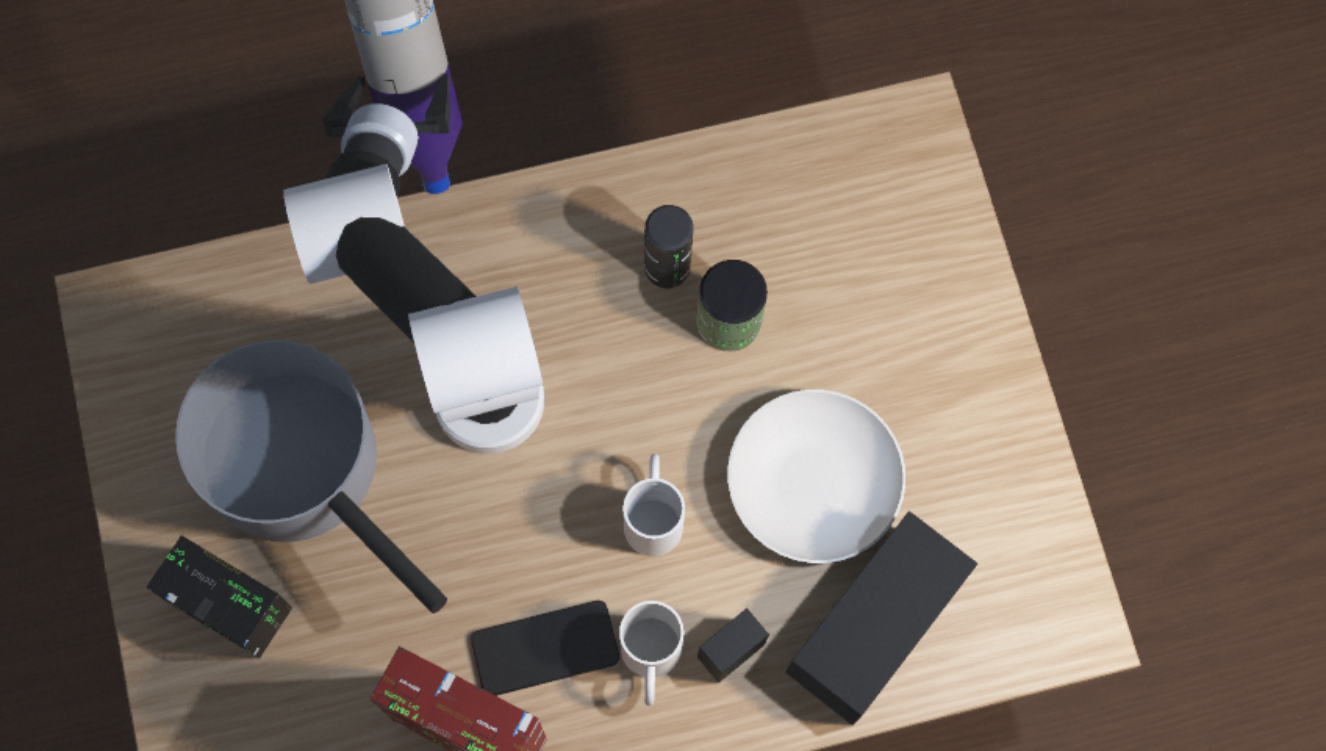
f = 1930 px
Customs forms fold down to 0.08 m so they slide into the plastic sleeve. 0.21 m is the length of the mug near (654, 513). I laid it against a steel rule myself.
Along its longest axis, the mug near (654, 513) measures 0.21 m.
